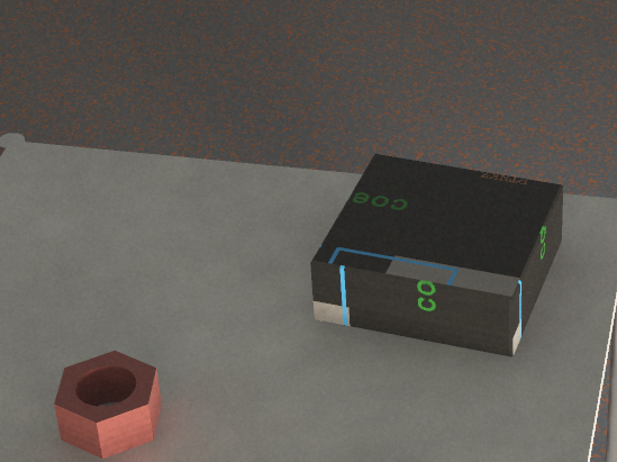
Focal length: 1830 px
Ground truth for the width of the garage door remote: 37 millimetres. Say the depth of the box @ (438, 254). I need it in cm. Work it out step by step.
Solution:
Actual size ≈ 8.4 cm
Endpoints: (329, 231), (547, 273)
Apparent size = √((547 - 329)² + (273 - 231)²) = 222 px
Depth = focal length × actual size / apparent size = 1830 × 8.4 / 222 = 69.2 cm
